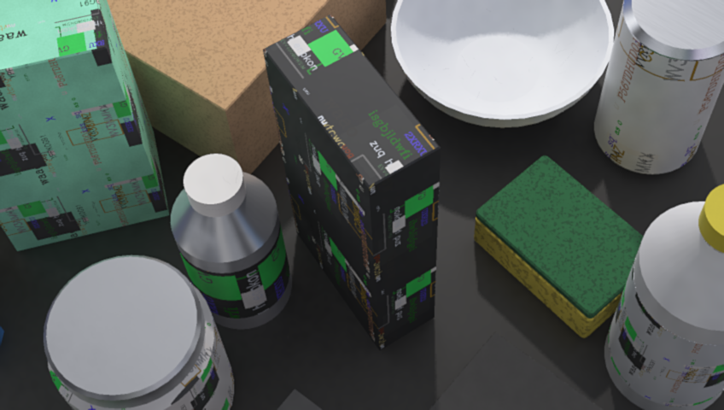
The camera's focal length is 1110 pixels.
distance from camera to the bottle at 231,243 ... 57.3 cm
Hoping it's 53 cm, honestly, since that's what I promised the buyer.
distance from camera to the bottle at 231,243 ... 57.3 cm
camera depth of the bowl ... 73.9 cm
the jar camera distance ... 54.1 cm
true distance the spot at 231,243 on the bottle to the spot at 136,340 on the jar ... 7.1 cm
